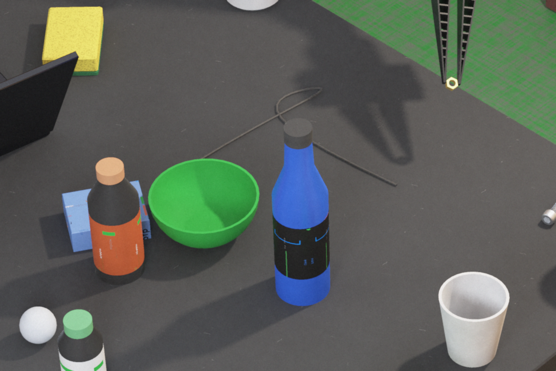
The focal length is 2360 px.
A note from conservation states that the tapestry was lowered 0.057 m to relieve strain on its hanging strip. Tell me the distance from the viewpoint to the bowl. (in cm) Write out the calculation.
Actual size: about 12.2 cm
Endpoints: (148, 203), (257, 203)
Apparent size = 257 - 148 = 109 px
Distance = focal length * actual size / apparent size = 2360 * 12.2 / 109 = 264.1 cm
